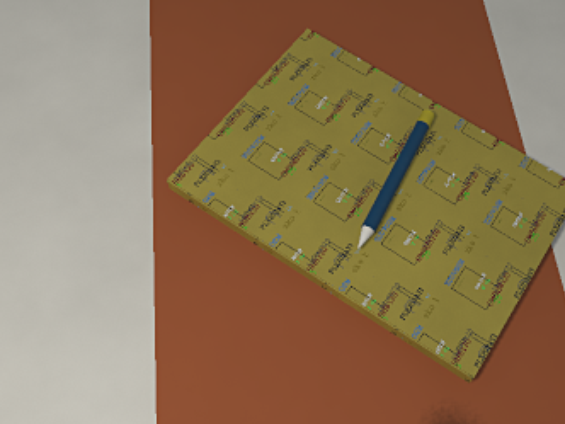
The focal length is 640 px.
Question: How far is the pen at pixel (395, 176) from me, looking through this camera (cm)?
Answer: About 40.4 centimetres.

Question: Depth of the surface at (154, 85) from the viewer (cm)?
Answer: About 46.6 centimetres.

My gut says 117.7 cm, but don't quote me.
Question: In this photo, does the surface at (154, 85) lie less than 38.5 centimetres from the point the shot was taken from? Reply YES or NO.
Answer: NO.

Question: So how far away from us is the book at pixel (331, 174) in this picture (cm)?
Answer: About 41.7 centimetres.

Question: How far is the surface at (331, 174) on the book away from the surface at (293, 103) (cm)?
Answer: About 6 centimetres.

